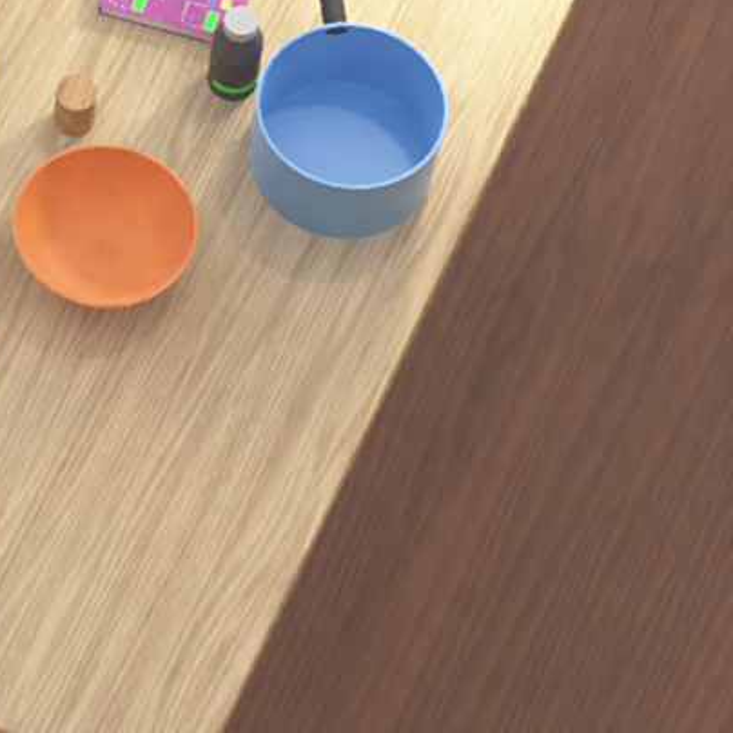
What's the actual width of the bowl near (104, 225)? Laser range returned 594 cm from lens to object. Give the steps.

Distance = 594.0 cm, as given
Opposite edges: (43, 163), (166, 286)
Size in pixels = sqrt((166 - 43)^2 + (286 - 163)^2) = 174 px
Focal length ≈ 5300 px
Real size = distance * size in pixels / focal length = 594.0 * 174 / 5300 = 19.5 cm
